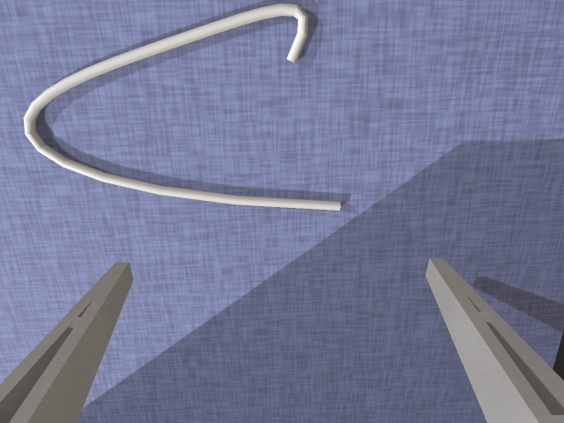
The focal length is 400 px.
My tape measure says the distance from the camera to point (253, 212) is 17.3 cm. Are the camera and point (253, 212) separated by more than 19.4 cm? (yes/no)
no
